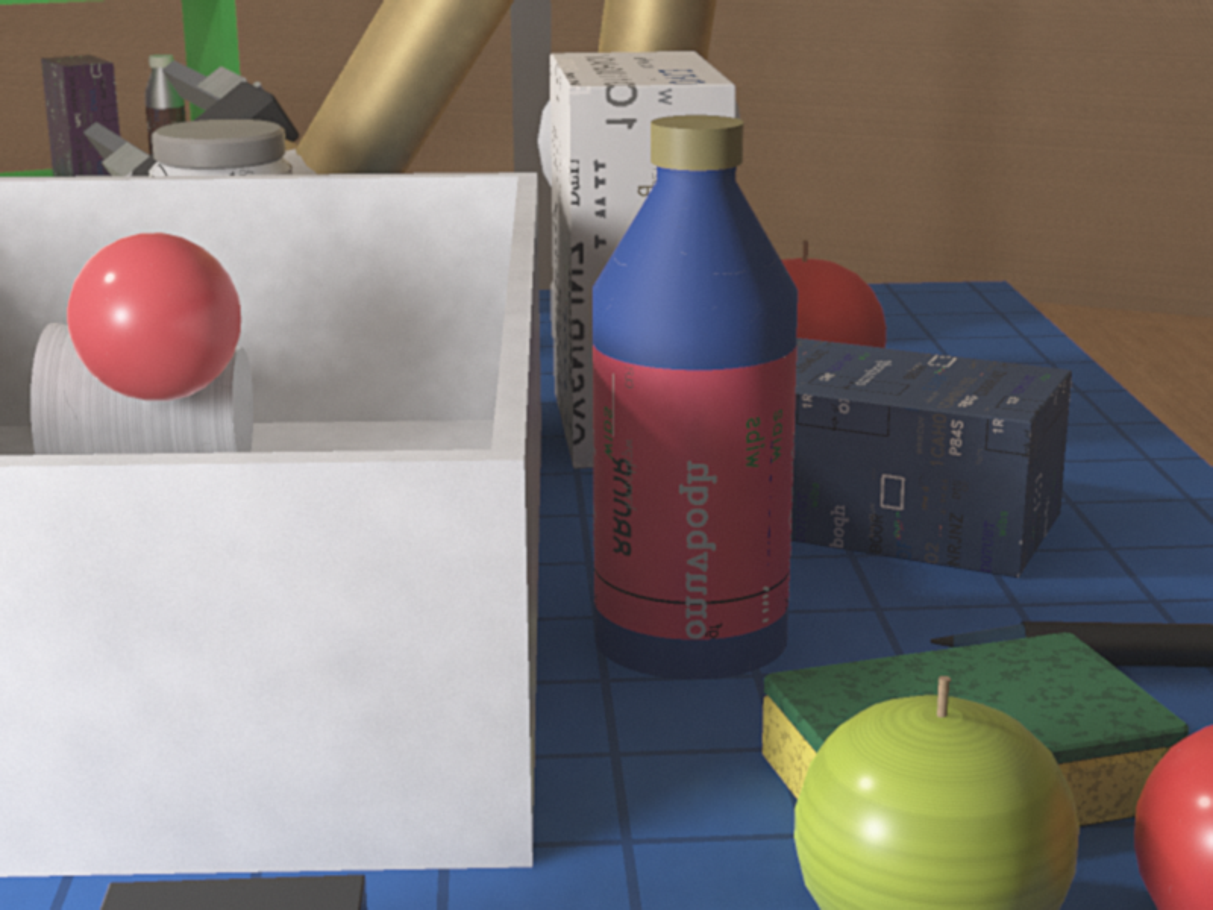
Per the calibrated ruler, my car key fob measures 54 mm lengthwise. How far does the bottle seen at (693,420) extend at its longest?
approx. 187 mm
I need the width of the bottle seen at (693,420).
approx. 66 mm
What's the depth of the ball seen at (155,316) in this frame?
approx. 695 mm
